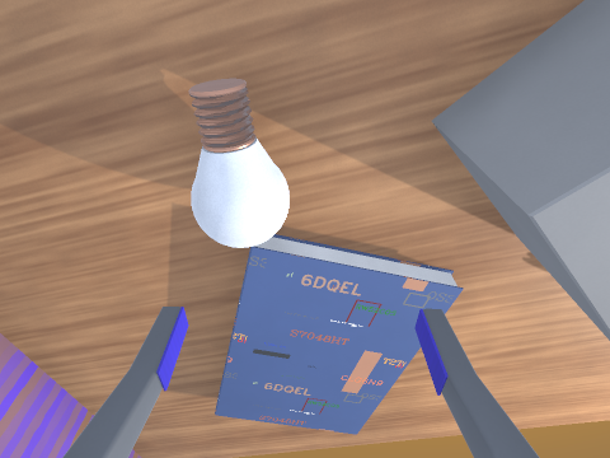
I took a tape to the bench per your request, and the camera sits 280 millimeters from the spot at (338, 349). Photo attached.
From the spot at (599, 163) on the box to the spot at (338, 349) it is 218 millimeters.
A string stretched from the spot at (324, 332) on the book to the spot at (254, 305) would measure 60 millimeters.
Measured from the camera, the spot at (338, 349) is 280 millimeters away.
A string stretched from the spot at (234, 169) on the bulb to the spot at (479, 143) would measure 110 millimeters.
